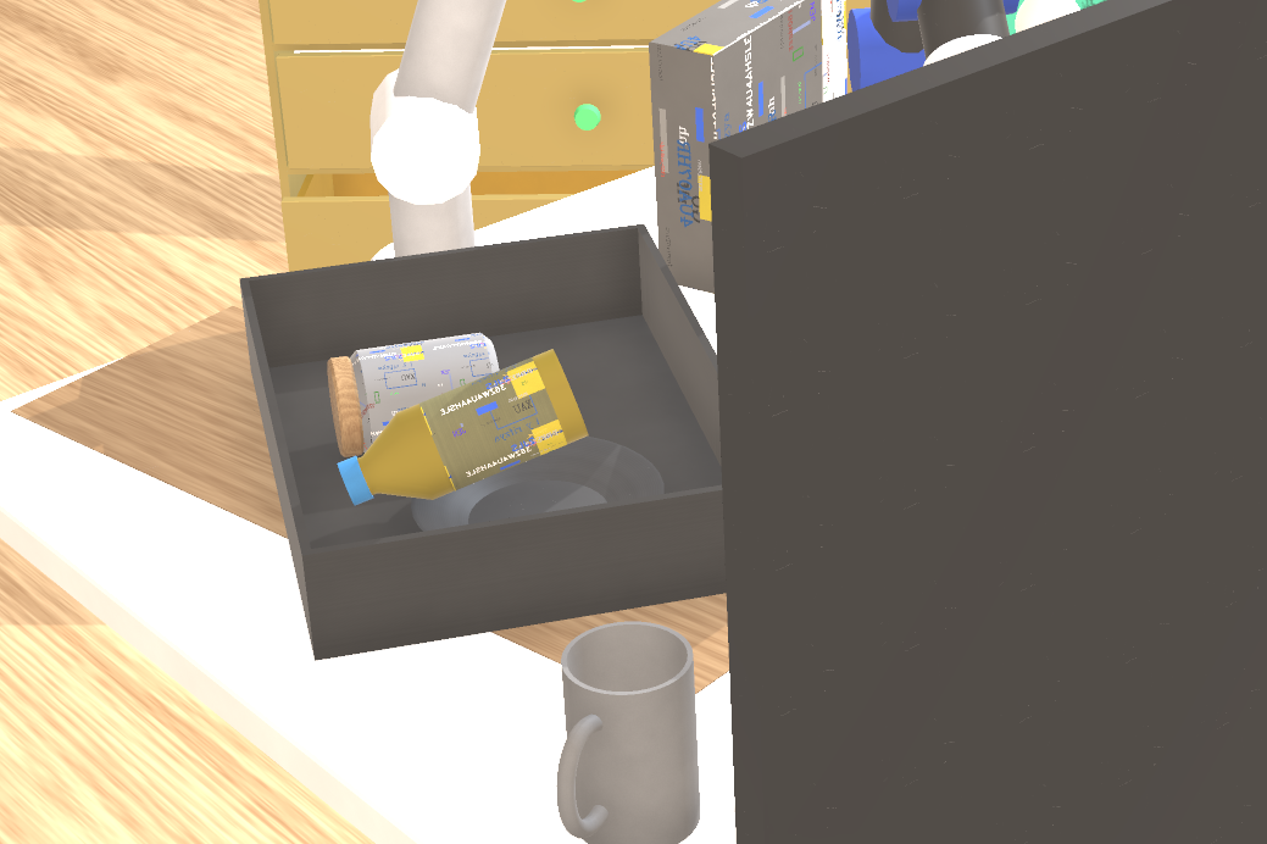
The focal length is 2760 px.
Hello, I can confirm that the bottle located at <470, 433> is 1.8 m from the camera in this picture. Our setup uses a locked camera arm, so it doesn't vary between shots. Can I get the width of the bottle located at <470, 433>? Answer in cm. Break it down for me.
Depth = 180.0 cm (as stated)
Opposite edges: (440, 394), (476, 481)
Span in pixels = sqrt((476 - 440)**2 + (481 - 394)**2) = 94 px
True span = depth * span in pixels / focal length = 180.0 * 94 / 2760 = 6.1 cm
